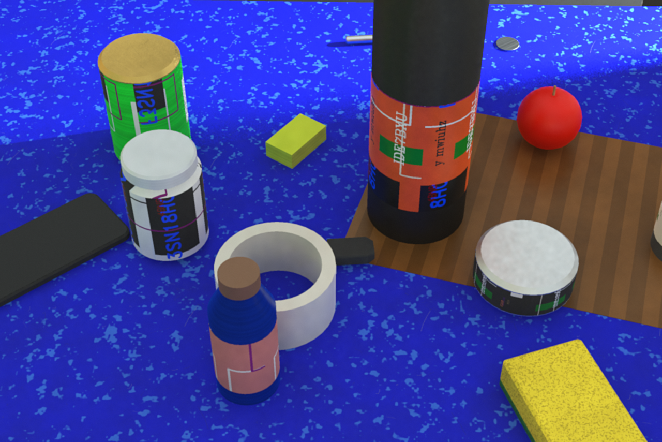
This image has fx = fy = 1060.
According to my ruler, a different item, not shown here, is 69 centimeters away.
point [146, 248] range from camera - 91 centimeters.
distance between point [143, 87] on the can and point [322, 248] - 22 centimeters.
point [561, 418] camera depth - 77 centimeters.
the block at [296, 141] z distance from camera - 101 centimeters.
